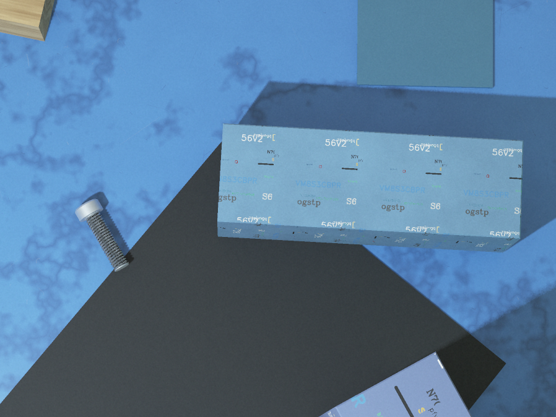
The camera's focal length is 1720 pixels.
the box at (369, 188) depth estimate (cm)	115
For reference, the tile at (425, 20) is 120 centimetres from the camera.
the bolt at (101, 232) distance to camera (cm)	116
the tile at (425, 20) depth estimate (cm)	120
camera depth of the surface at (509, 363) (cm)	117
